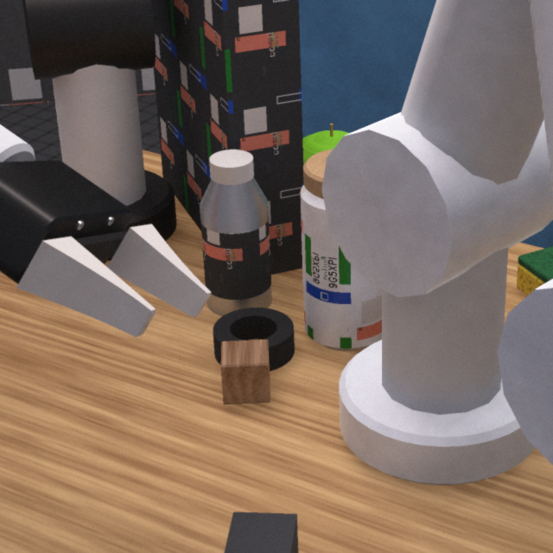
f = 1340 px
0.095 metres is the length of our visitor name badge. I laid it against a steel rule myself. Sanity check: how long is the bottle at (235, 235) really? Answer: 0.11 metres.
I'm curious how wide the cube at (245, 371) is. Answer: 0.03 metres.
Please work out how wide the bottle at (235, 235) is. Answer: 0.05 metres.
